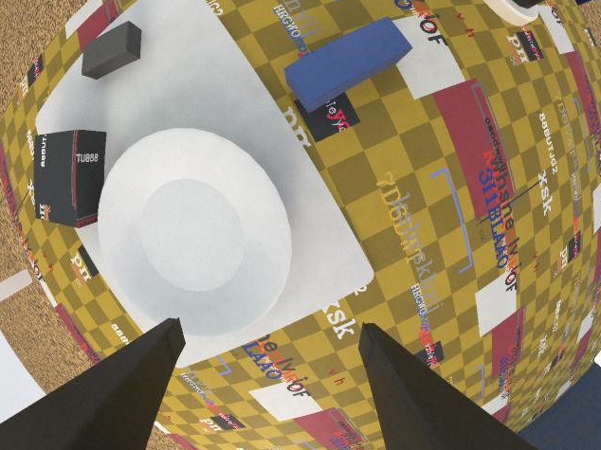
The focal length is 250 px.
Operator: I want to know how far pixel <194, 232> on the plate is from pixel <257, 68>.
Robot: 5.3 in
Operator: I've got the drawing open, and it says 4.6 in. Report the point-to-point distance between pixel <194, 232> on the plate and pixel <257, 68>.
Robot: 4.6 in
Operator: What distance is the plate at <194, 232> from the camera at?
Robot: 6.3 in
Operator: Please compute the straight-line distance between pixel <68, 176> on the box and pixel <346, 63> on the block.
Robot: 7.6 in
